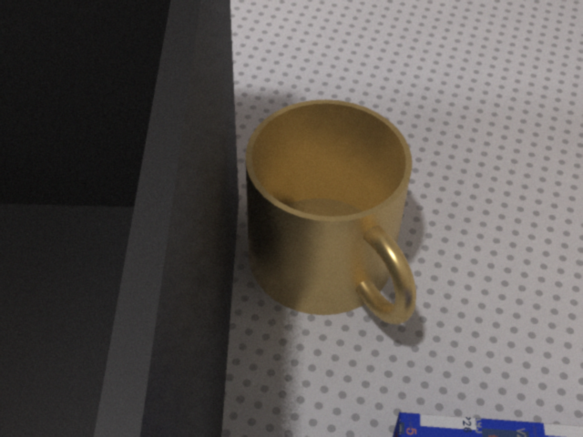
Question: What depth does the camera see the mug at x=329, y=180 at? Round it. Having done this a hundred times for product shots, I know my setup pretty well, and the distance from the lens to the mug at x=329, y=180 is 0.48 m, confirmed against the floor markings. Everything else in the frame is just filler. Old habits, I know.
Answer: 0.48 m

